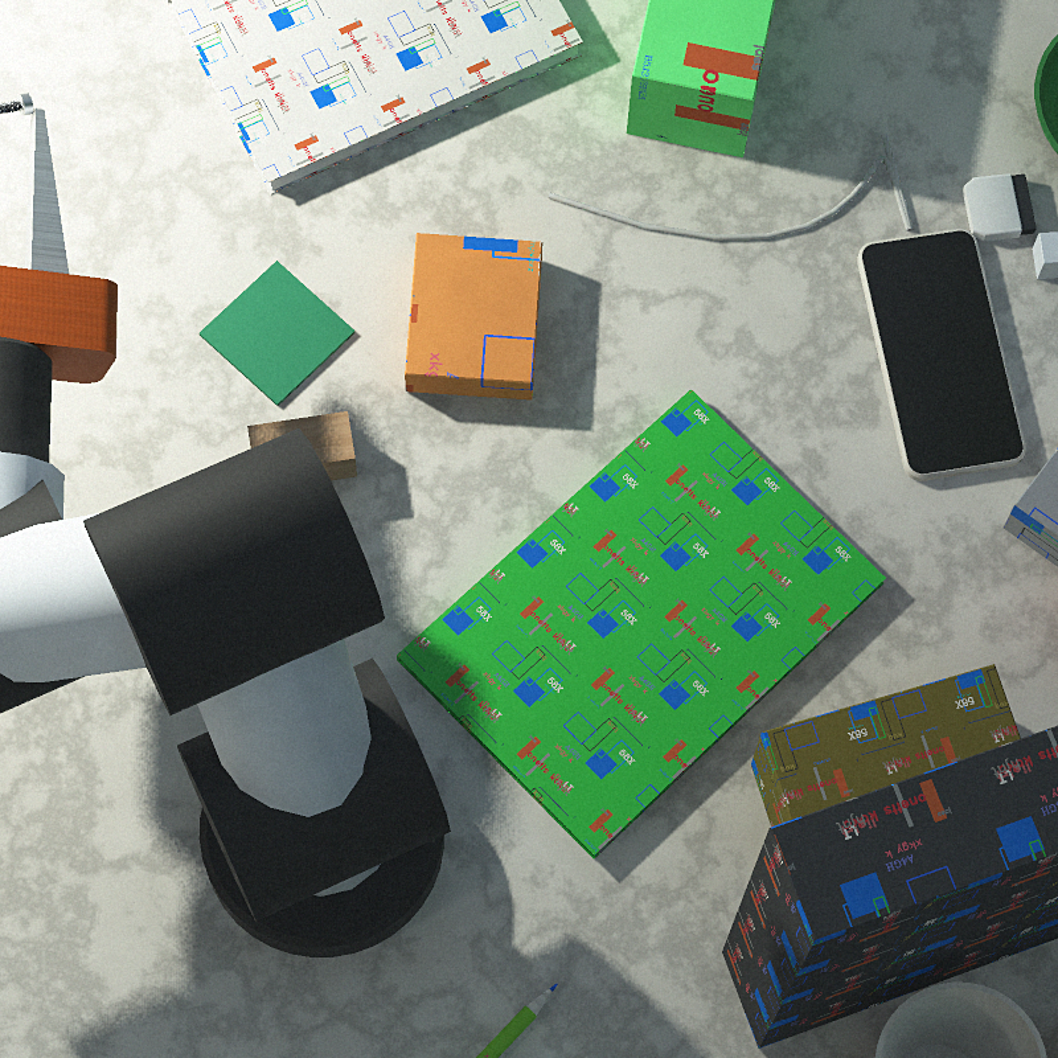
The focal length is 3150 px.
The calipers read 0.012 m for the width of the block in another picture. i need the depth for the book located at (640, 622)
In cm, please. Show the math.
Actual span ≈ 15.2 cm
Edge pixels: (547, 519), (738, 721)
Span in the image = √((738 − 547)² + (721 − 519)²) = 278 px
Depth = focal length × actual span / span in the image = 3150 × 15.2 / 278 = 172.2 cm
